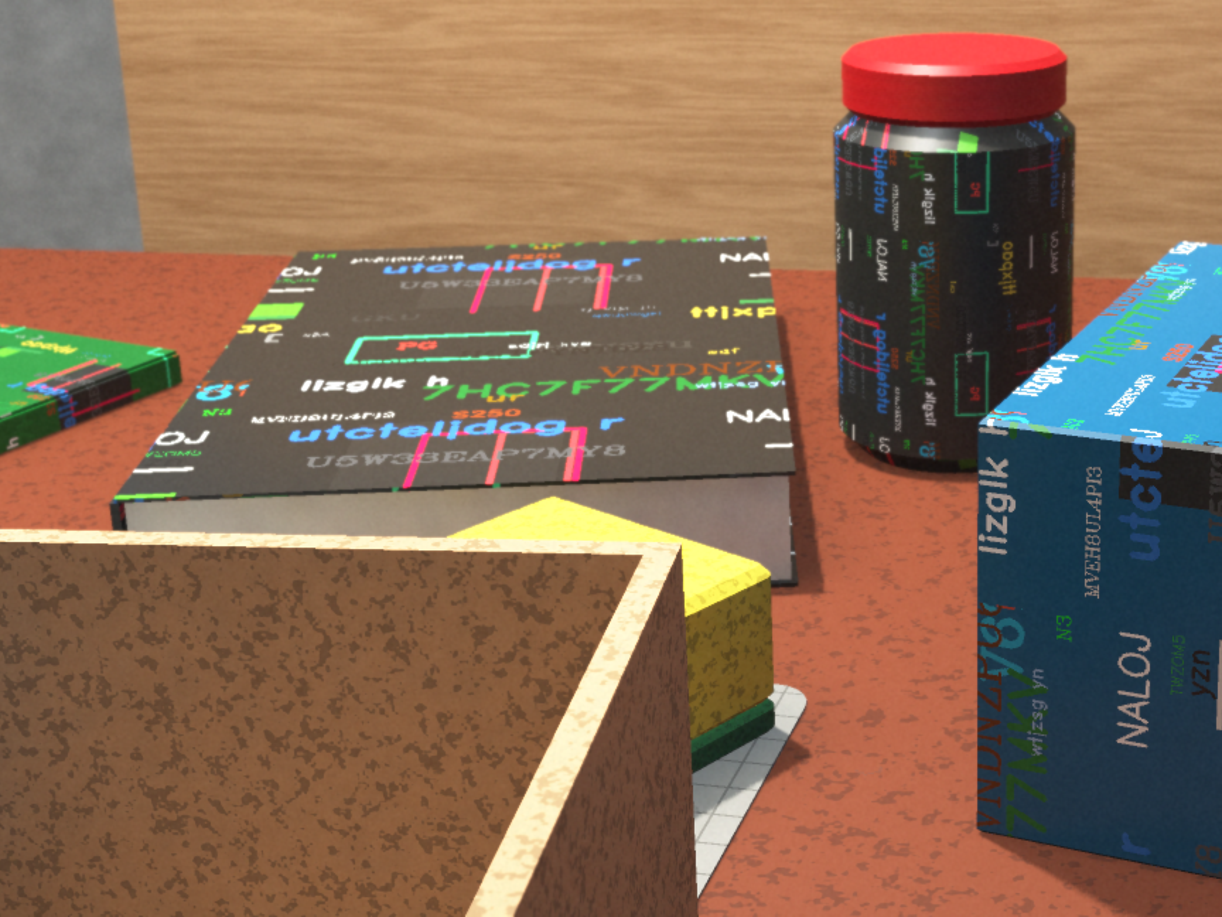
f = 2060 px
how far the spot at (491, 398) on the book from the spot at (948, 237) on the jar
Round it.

5 inches

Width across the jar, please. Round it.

2 inches

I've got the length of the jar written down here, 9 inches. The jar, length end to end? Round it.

9 inches

